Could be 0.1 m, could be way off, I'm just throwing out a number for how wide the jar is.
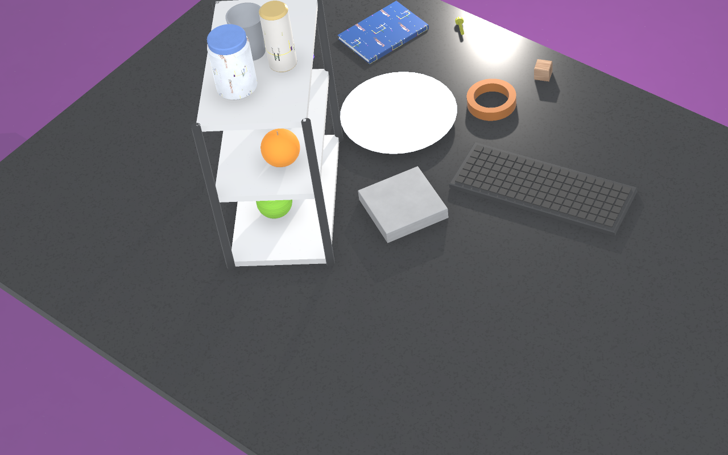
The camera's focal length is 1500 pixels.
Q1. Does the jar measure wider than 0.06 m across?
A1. yes

